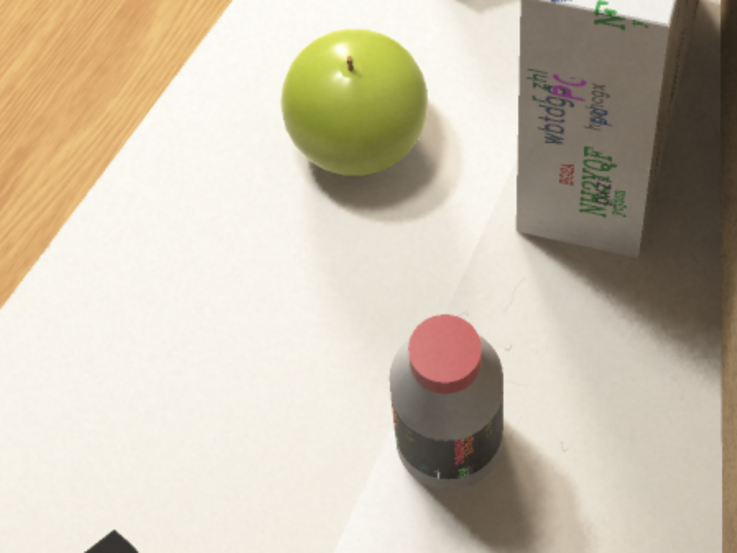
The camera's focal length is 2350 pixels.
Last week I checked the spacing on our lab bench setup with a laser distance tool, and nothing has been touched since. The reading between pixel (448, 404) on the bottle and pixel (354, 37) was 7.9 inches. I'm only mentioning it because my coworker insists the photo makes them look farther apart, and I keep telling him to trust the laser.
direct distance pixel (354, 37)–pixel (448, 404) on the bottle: 7.9 inches.
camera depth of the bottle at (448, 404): 38.4 inches.
